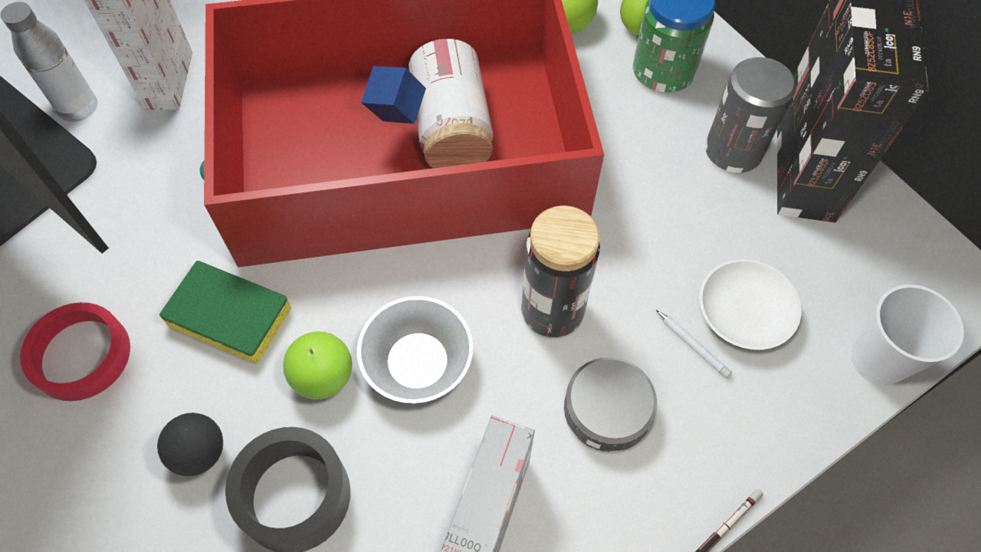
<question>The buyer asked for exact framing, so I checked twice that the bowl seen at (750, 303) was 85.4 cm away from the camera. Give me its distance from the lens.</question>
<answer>85.4 cm.</answer>
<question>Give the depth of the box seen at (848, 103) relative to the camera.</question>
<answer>About 74.5 cm.</answer>
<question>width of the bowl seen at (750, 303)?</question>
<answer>About 10.2 cm.</answer>
